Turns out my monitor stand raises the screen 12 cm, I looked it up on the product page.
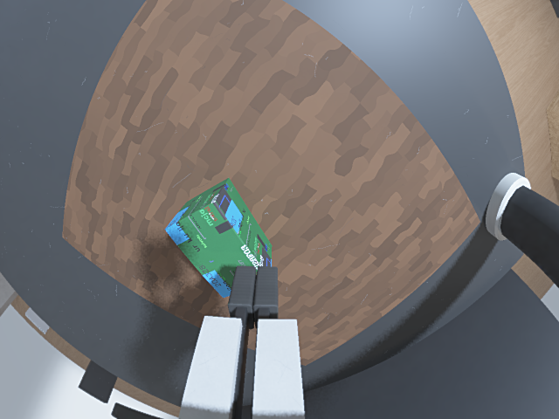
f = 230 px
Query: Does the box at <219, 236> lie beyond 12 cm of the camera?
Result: yes
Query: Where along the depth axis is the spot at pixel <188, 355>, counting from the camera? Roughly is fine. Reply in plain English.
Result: Its depth is about 30 cm.
